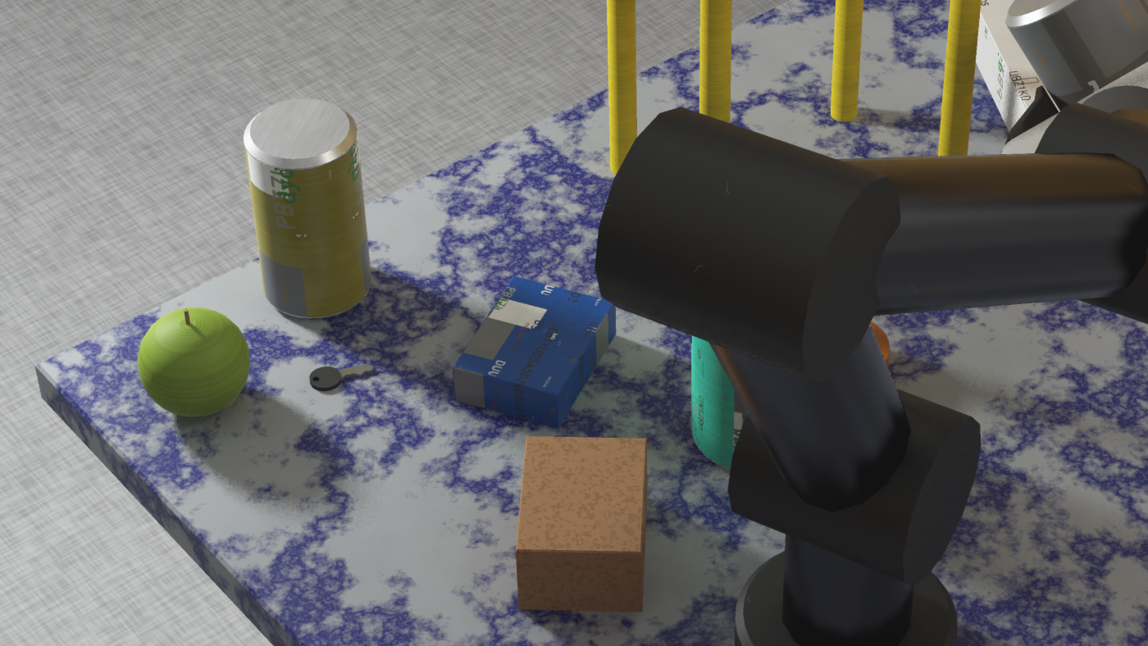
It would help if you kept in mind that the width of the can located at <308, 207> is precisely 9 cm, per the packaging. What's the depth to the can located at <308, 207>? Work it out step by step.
Real size ≈ 9.0 cm (from the question)
Opposite edges: (253, 215), (363, 201)
Size in pixels = √((363 - 253)² + (215 - 201)²) = 111 px
Focal length ≈ 2720 px
Depth = focal length · real size / size in pixels = 2720 · 9.0 / 111 = 220.5 cm
